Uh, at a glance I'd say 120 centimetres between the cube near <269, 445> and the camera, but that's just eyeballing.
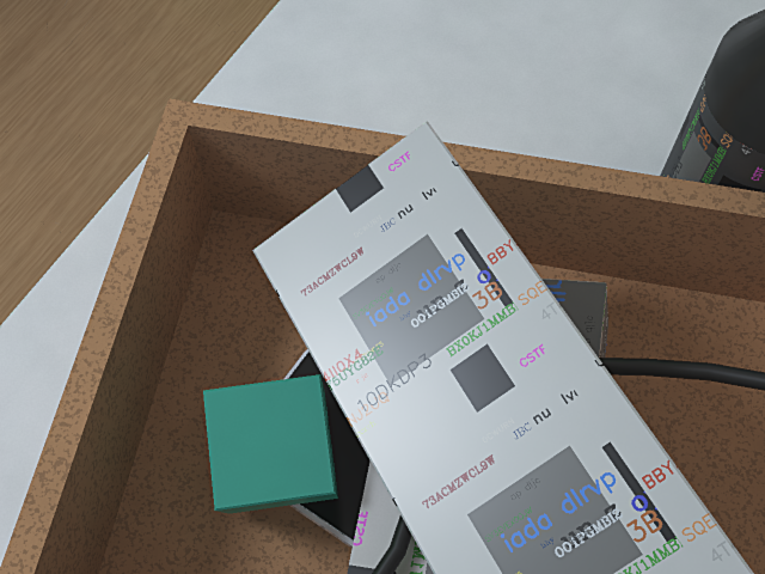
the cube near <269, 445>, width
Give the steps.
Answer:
Distance from the camera ≈ 38.8 cm
Edges: (209, 452), (329, 436)
Apparent size = √((329 − 209)² + (452 − 436)²) = 121 px
Focal length ≈ 990 px
Physical size = distance from the camera × apparent size ÷ focal length = 38.8 × 121 ÷ 990 = 4.7 cm
